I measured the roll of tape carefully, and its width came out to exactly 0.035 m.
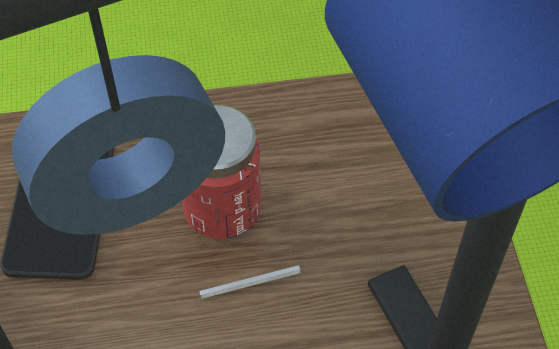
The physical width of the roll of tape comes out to 0.035 m.
